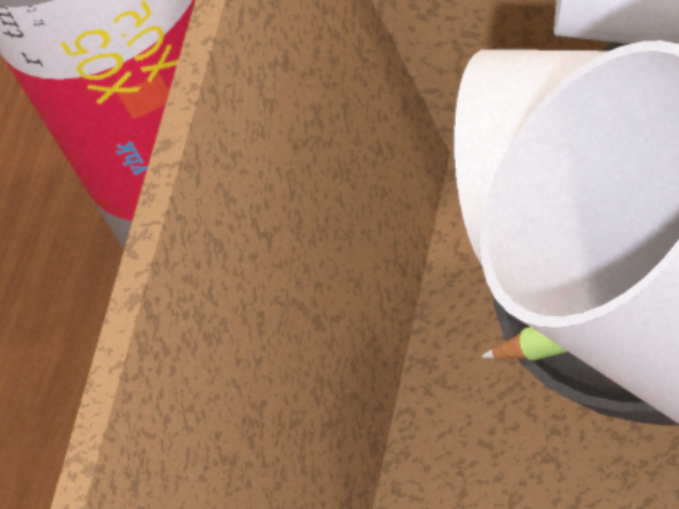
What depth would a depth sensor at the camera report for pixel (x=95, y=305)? 1266 millimetres
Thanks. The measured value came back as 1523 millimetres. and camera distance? 1523 millimetres
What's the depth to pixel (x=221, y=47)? 1295 millimetres
